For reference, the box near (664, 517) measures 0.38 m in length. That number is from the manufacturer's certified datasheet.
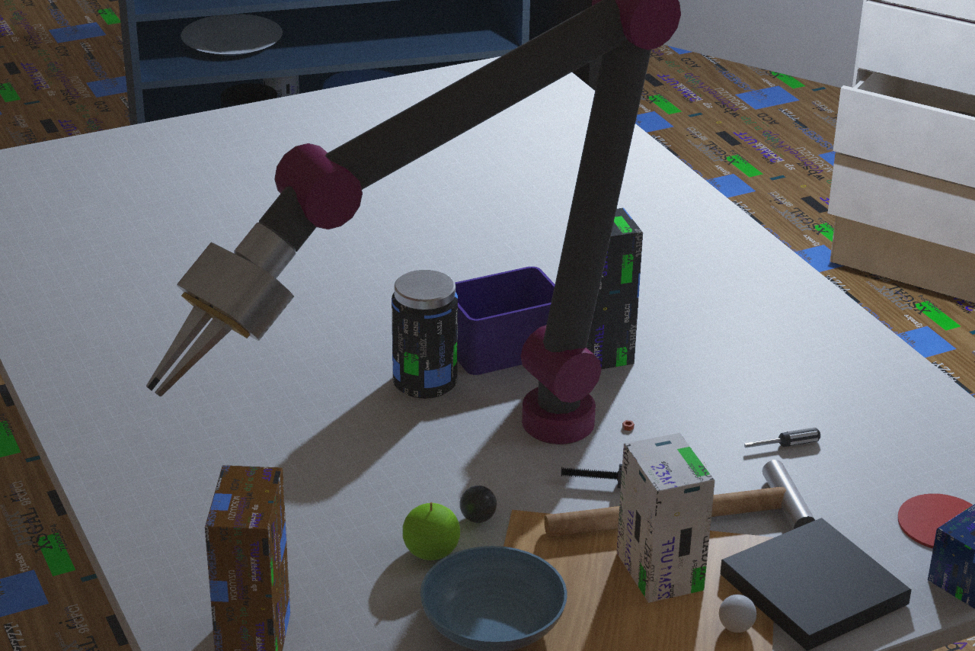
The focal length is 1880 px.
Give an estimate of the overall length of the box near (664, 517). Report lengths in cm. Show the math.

Physical size ≈ 38.0 cm (from the question)
So the length is 38.0 cm.
